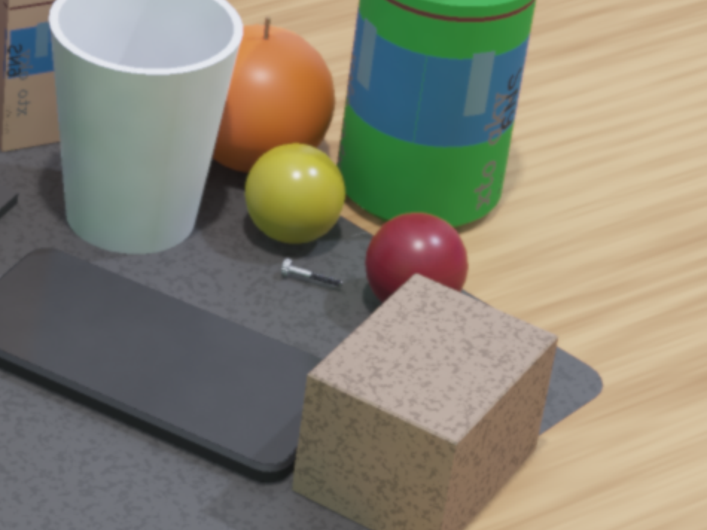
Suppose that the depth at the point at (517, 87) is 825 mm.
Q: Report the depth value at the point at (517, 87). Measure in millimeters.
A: 825 mm
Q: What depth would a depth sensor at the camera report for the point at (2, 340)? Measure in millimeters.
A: 759 mm
